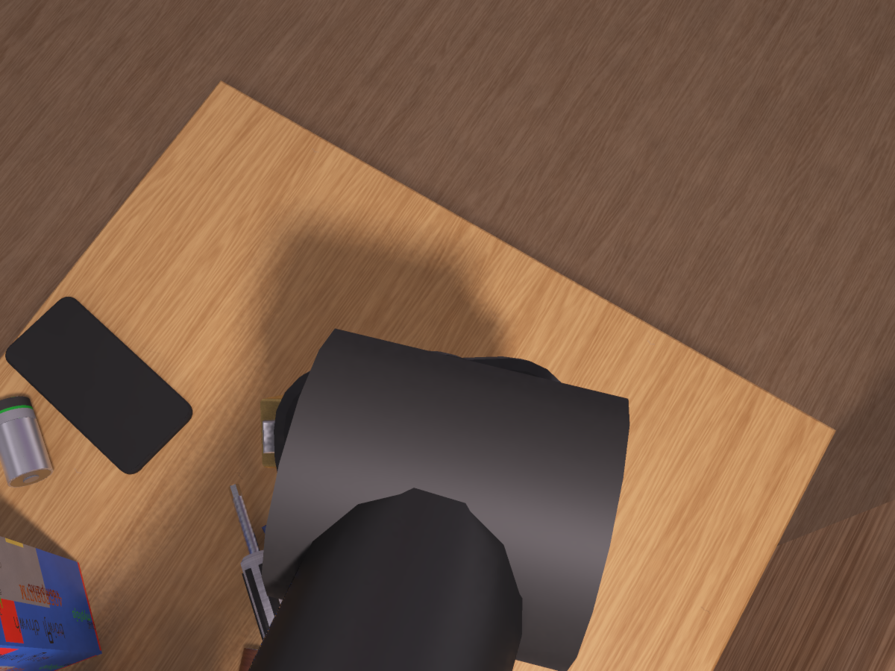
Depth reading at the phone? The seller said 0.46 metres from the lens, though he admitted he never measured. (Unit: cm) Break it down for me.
Actual size ≈ 7.0 cm
Edge pixels: (66, 417), (130, 350)
Size in pixels = √((130 − 66)² + (417 − 350)²) = 93 px
Focal length ≈ 1040 px
Distance from the camera = focal length × actual size / size in pixels = 1040 × 7.0 / 93 = 78.3 cm
